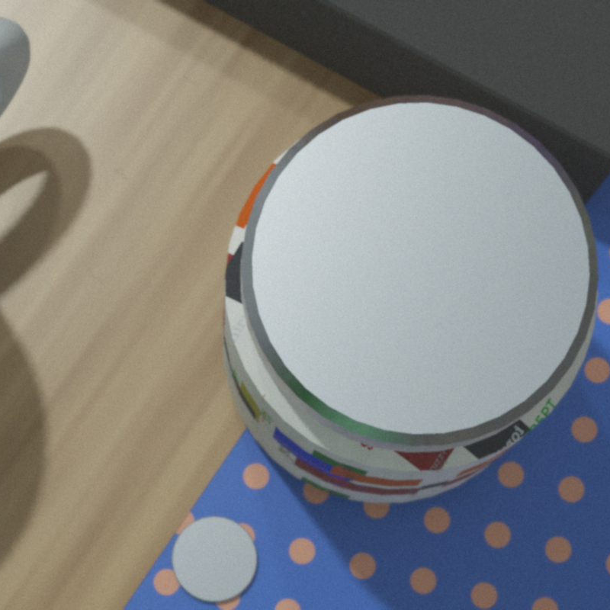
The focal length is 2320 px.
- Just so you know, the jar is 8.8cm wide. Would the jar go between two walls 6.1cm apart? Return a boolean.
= False
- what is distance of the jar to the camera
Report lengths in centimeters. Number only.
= 53.2
